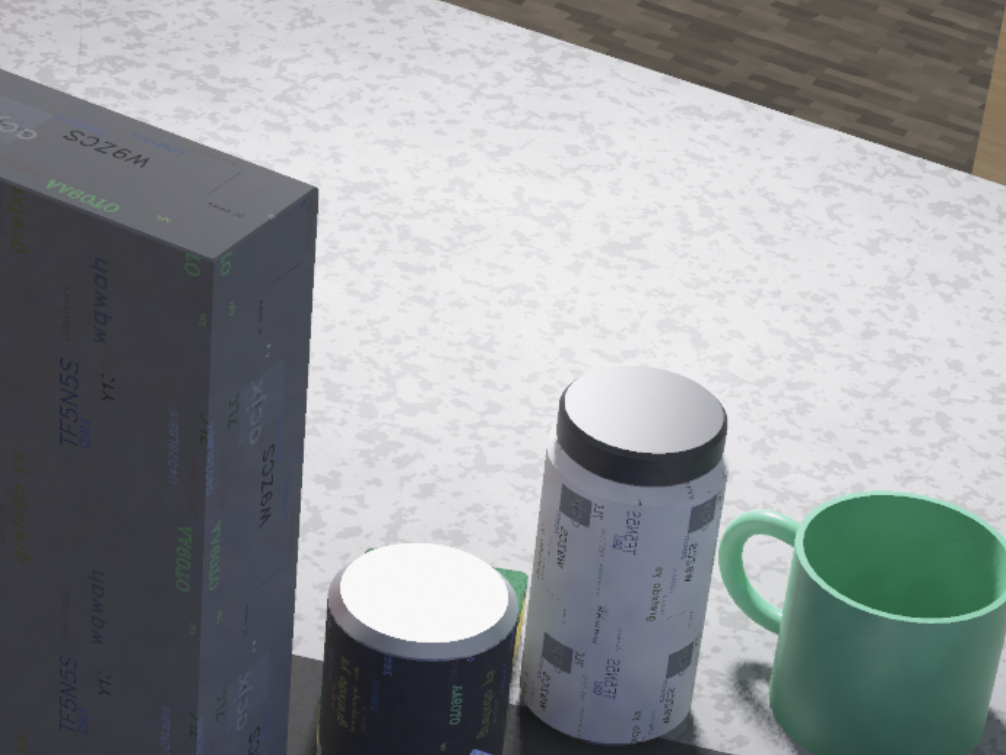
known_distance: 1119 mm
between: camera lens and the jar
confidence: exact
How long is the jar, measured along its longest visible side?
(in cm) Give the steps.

Distance from the camera ≈ 111.9 cm (given)
Edge pixels: (604, 743), (648, 366)
Span in the image = √((648 − 604)² + (743 − 366)²) = 380 px
Focal length ≈ 3120 px
Real span = distance from the camera × span in the image ÷ focal length = 111.9 × 380 ÷ 3120 = 13.6 cm
